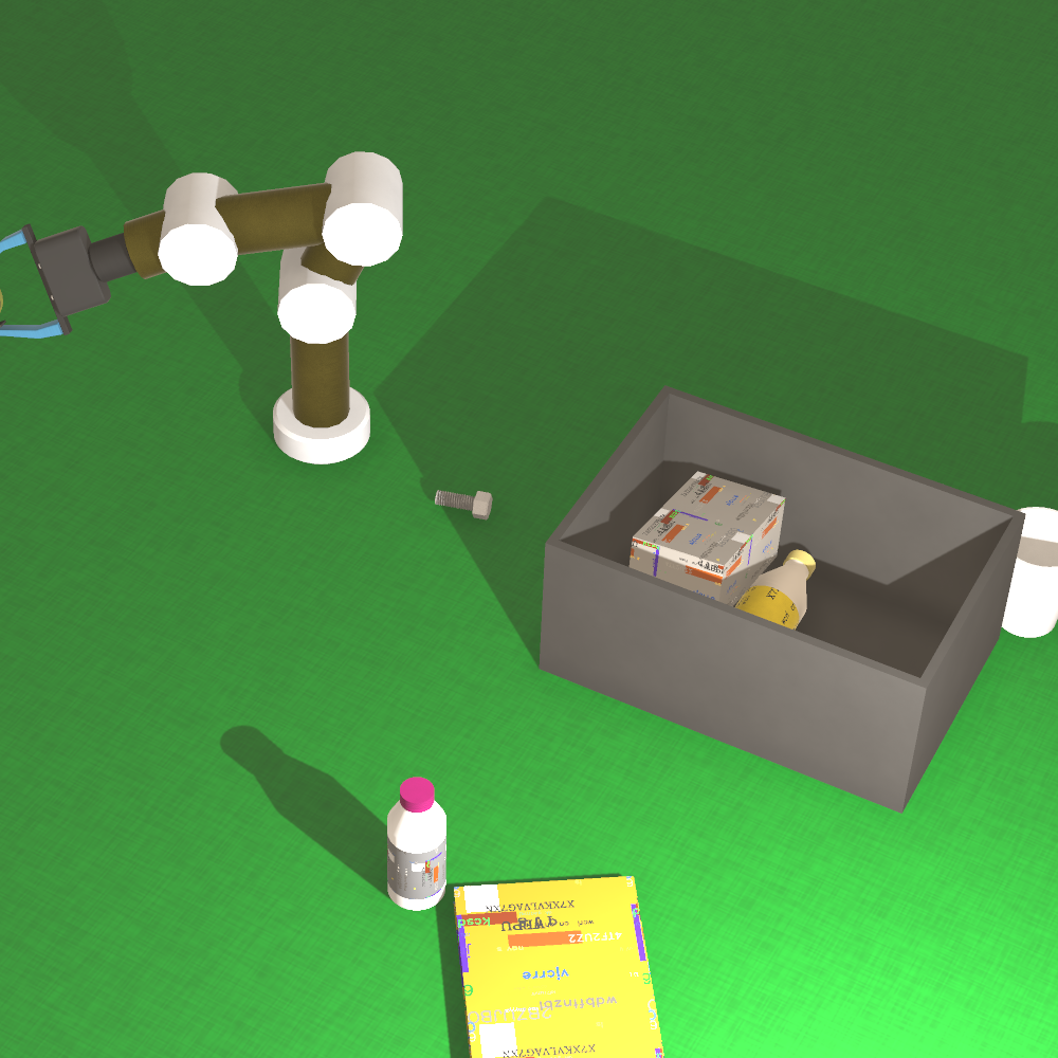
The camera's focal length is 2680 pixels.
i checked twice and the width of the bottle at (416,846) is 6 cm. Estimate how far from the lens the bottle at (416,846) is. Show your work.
True span ≈ 6.0 cm, as given
Edge pixels: (387, 843), (445, 843)
Apparent span = 445 - 387 = 58 px
Distance = focal length · true span / apparent span = 2680 · 6.0 / 58 = 277.2 cm
